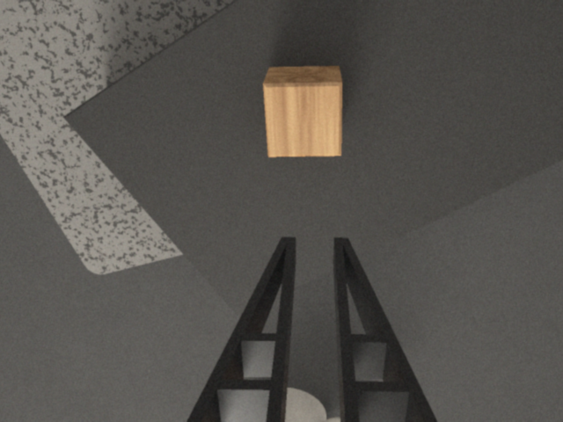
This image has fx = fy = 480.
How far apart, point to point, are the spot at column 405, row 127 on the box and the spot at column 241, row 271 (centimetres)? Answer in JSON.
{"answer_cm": 10.9}
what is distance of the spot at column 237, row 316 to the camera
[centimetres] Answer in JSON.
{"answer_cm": 32.7}
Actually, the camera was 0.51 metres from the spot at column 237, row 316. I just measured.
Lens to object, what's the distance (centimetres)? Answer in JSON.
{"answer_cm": 51}
